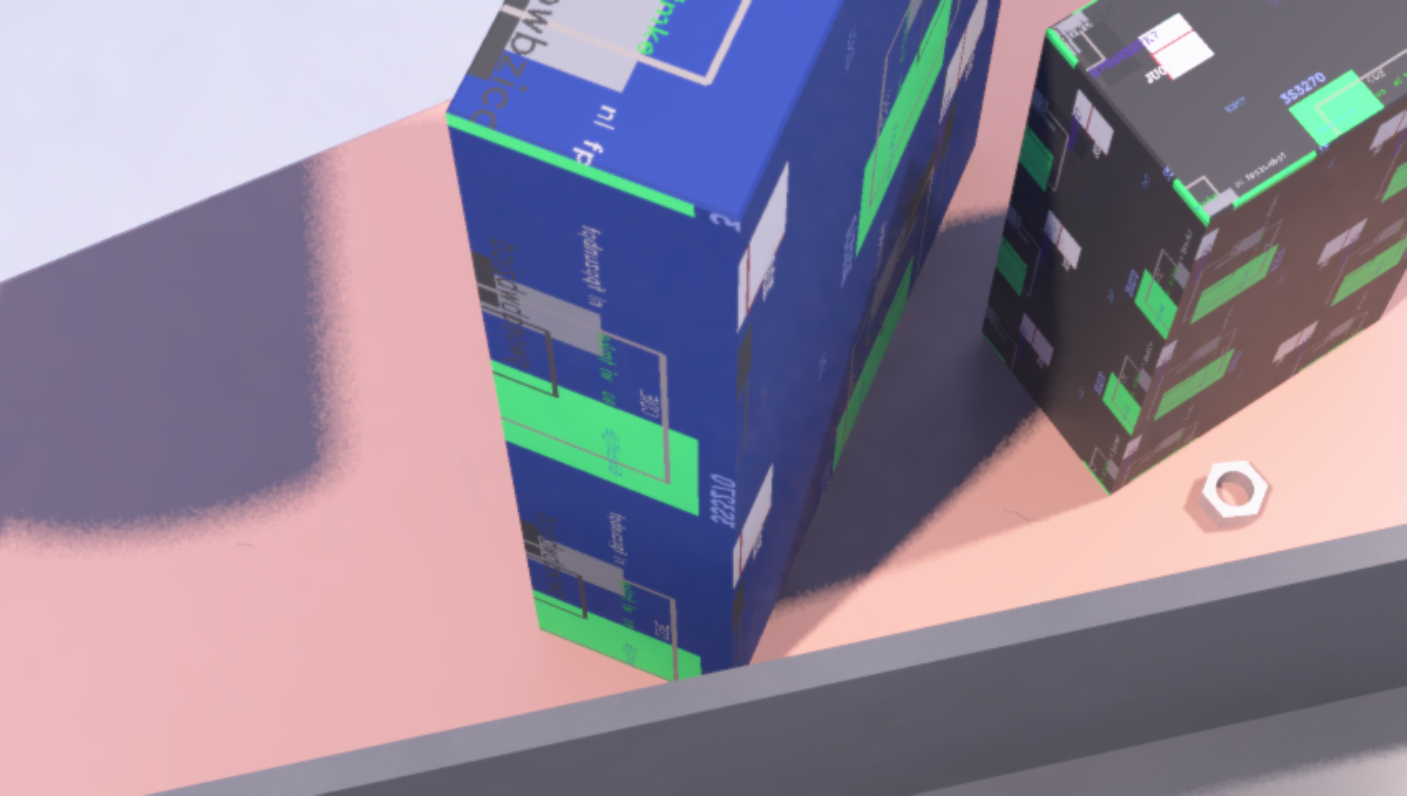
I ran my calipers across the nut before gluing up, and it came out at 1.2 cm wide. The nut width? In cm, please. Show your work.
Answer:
Physical size ≈ 1.2 cm (as stated)
No estimate is needed, so the answer is 1.2 cm.
